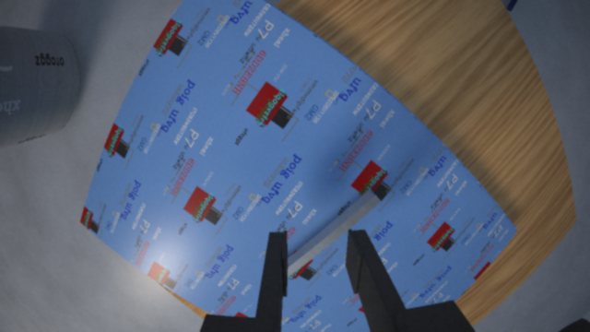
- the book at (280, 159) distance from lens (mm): 125
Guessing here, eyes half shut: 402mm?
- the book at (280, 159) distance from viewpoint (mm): 125
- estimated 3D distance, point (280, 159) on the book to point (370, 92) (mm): 51
